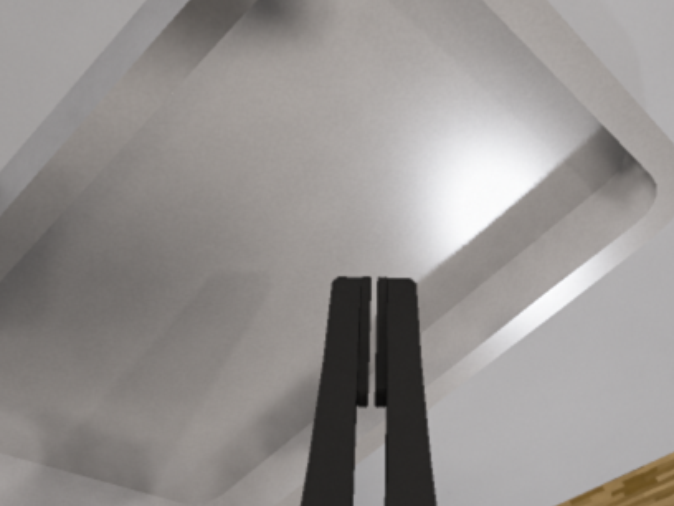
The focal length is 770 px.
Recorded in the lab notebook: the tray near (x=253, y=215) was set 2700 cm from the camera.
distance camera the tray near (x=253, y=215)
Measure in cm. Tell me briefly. That 2700 cm doesn't fit this picture. I'd estimate 16.3 cm.
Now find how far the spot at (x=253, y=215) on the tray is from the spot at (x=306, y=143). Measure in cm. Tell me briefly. I get 2.1 cm.
